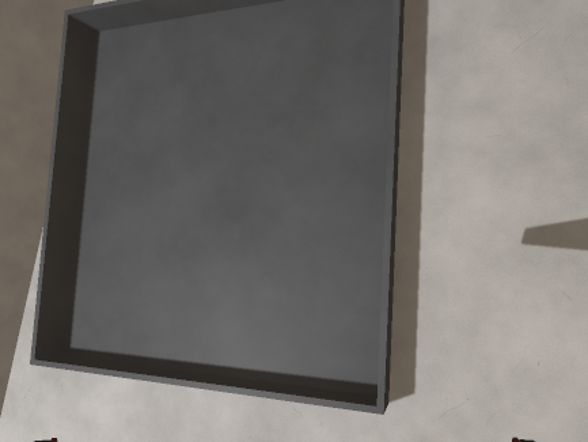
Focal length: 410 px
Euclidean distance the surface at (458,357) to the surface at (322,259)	4.4 inches
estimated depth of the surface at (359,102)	12.1 inches
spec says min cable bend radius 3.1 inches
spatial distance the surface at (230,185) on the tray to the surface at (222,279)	2.9 inches
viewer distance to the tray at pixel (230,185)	13 inches
